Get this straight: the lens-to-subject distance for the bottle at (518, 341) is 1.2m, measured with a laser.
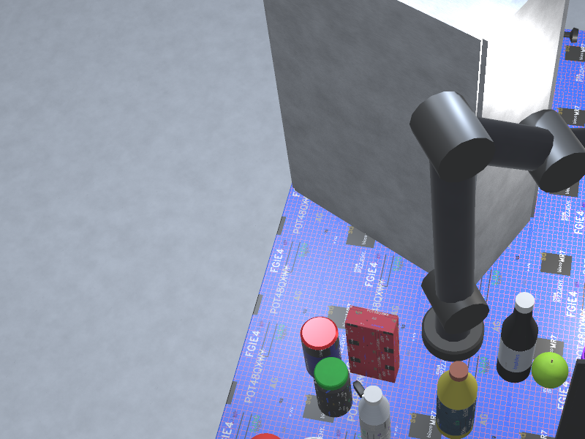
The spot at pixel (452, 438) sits 1.2m from the camera.
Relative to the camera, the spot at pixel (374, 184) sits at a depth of 1.3m.
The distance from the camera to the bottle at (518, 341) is 1.2m.
